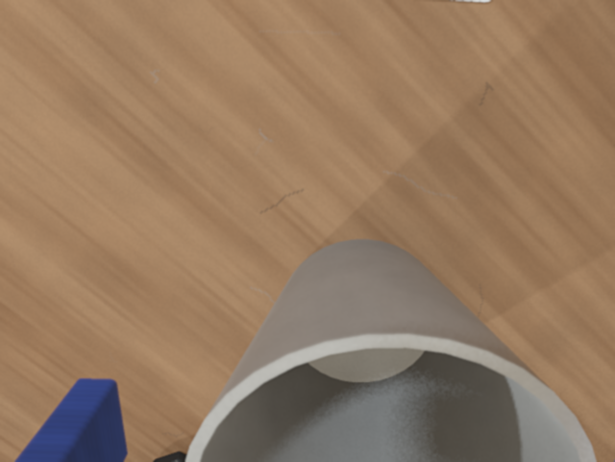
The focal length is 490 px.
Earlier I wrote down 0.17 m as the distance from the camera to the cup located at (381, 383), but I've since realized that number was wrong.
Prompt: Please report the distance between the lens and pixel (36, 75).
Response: approx. 0.17 m

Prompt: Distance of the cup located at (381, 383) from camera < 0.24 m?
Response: yes

